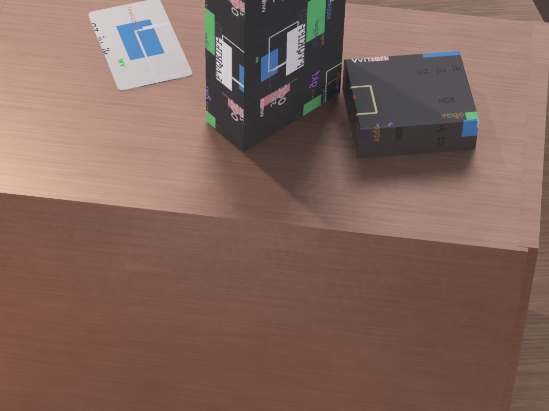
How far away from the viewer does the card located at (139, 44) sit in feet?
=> 4.5
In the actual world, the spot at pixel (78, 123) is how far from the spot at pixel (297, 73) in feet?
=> 0.5
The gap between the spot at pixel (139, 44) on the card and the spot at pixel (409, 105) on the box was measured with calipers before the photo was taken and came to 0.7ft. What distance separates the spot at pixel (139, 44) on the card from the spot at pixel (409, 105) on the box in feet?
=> 0.7
